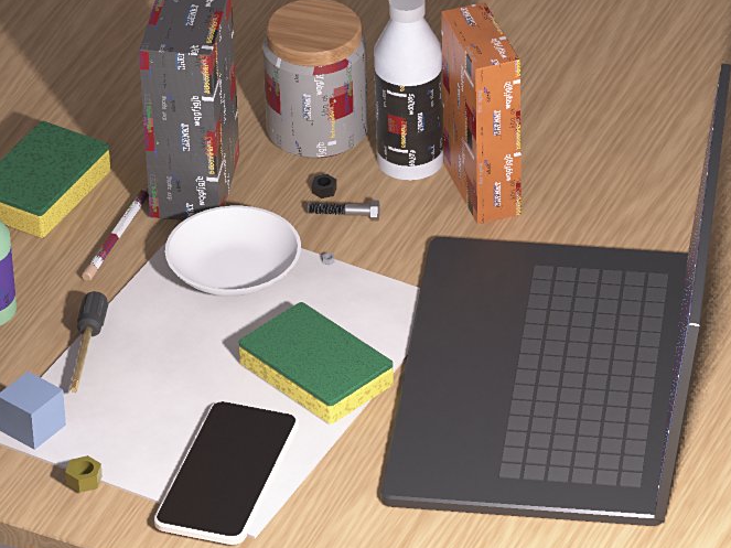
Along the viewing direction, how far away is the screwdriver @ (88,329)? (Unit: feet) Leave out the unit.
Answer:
12.5
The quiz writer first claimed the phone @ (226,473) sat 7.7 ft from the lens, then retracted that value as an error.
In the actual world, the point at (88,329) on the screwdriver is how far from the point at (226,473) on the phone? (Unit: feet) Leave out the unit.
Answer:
0.7
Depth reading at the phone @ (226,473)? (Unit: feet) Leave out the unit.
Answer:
12.1
